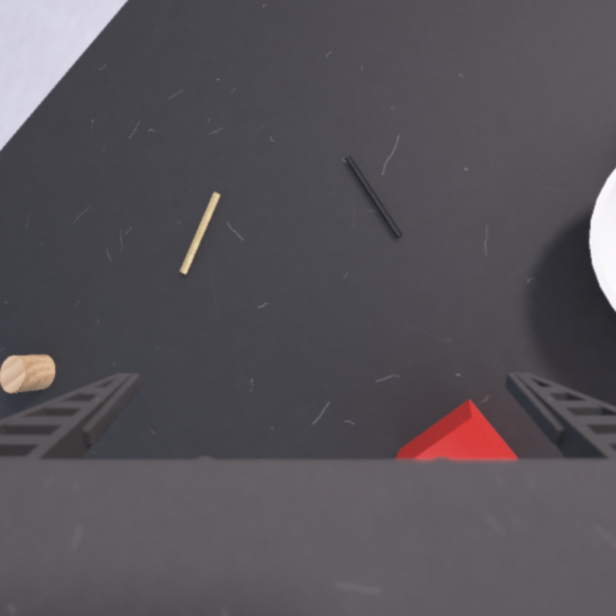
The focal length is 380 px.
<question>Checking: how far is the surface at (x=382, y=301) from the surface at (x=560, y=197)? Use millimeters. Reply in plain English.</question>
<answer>Approximately 107 millimeters.</answer>
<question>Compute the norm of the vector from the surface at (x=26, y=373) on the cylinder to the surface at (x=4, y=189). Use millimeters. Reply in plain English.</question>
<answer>Straight line: 187 millimeters.</answer>
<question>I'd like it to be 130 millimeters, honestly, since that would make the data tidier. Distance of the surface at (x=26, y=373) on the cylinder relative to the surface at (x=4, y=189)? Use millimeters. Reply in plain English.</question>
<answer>Looks like 187 millimeters.</answer>
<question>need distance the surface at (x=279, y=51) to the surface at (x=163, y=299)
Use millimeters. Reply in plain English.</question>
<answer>It's about 195 millimeters.</answer>
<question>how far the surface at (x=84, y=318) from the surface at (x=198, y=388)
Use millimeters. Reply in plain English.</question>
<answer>I get 121 millimeters.</answer>
